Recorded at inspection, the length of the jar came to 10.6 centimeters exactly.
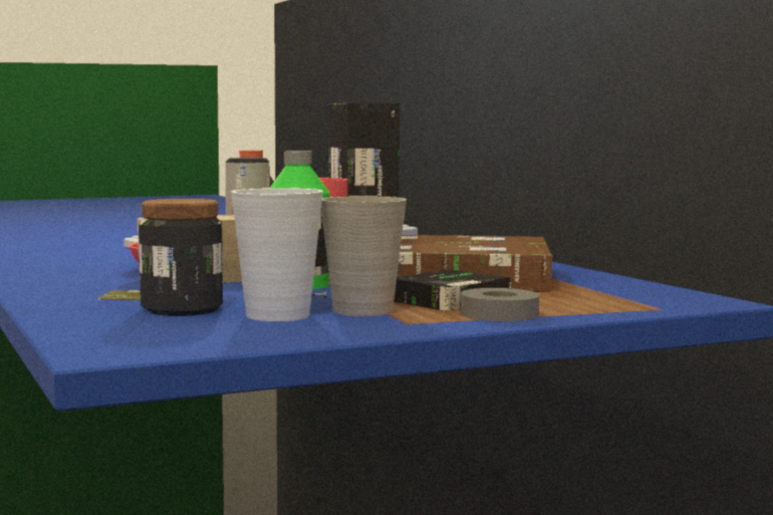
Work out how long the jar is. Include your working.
Real size = 10.6 cm (as stated)
There's nothing to calculate: the length is 10.6 cm.
